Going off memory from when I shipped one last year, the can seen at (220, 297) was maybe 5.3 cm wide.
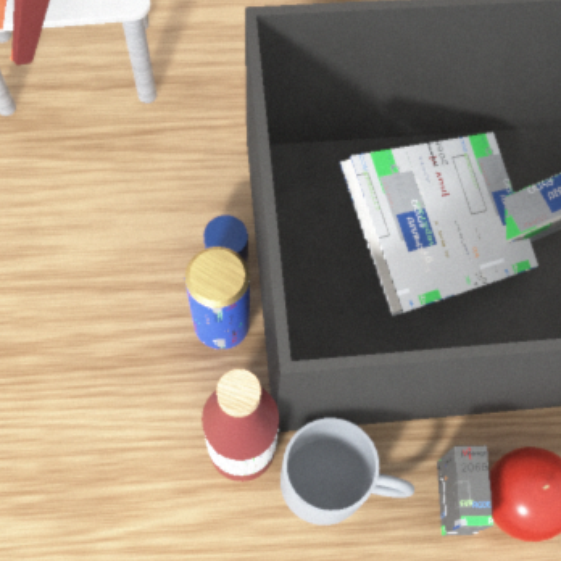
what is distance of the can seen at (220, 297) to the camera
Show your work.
Physical size ≈ 4.9 cm
Edges: (189, 298), (249, 298)
Apparent size = 249 - 189 = 60 px
Focal length ≈ 970 px
Depth = focal length · physical size / apparent size = 970 · 4.9 / 60 = 79.2 cm
